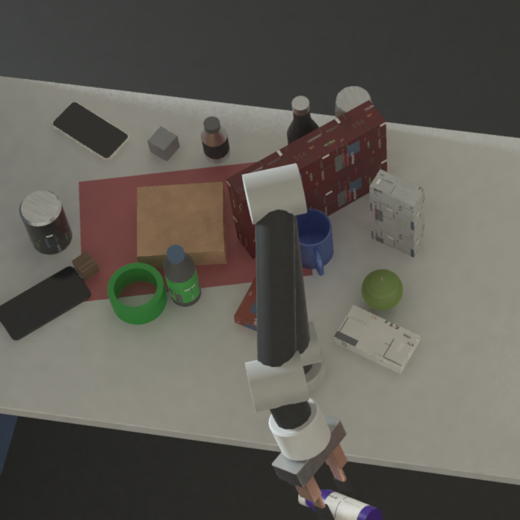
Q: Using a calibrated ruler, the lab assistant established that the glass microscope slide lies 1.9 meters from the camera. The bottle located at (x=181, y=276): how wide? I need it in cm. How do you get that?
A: Depth ≈ 270.9 cm
Edge pixels: (166, 279), (196, 271)
Size in the image = √((196 - 166)² + (279 - 271)²) = 31 px
Focal length ≈ 1580 px
Real size = depth · size in the image / focal length = 270.9 · 31 / 1580 = 5.3 cm
